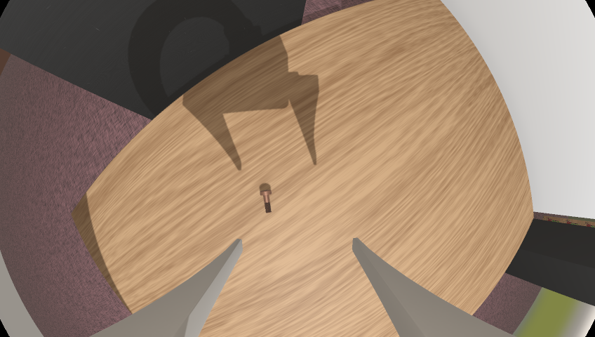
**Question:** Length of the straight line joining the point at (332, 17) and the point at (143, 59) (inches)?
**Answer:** Straight-line distance, the point at (332, 17) to the point at (143, 59): 21 inches.

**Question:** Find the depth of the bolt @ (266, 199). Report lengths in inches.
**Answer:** Seen from the camera, the bolt @ (266, 199) lies at a depth of 8 inches.

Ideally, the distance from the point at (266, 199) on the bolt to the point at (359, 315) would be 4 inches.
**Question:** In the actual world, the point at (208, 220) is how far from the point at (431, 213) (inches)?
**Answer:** Measured point to point, the point at (208, 220) and the point at (431, 213) are 11 inches apart.

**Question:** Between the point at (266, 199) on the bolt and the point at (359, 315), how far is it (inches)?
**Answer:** A straight line from the point at (266, 199) on the bolt to the point at (359, 315) would be 8 inches long.

